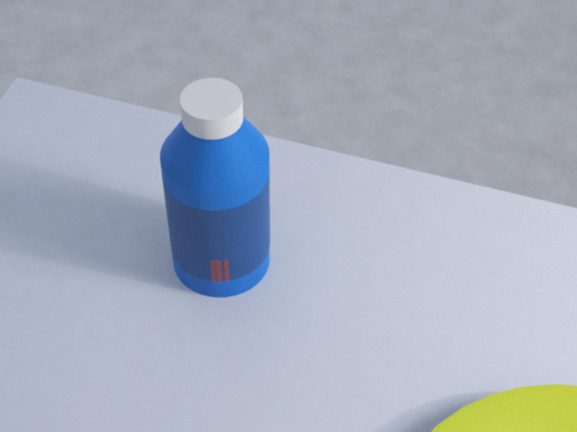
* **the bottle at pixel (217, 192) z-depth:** 47.1 centimeters.
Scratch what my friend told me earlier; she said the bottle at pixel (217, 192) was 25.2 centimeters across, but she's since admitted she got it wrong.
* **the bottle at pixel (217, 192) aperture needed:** 5.4 centimeters.
